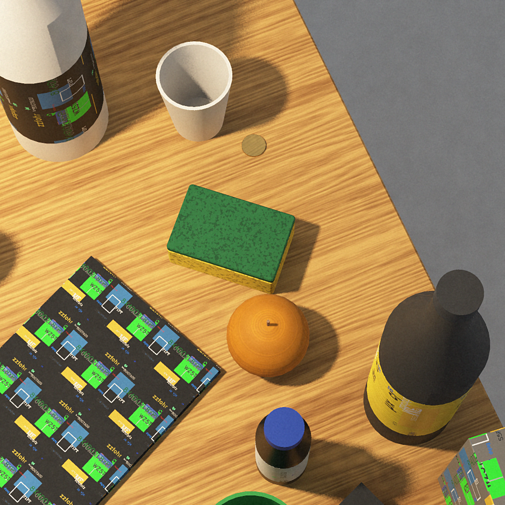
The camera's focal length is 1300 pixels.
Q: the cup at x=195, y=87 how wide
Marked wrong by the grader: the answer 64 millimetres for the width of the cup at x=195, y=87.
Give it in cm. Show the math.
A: Distance from the camera ≈ 110.3 cm
Edge pixels: (165, 104), (232, 75)
Size in the image = √((232 − 165)² + (104 − 75)²) = 73 px
Real size = distance from the camera × size in the image / focal length = 110.3 × 73 / 1300 = 6.2 cm
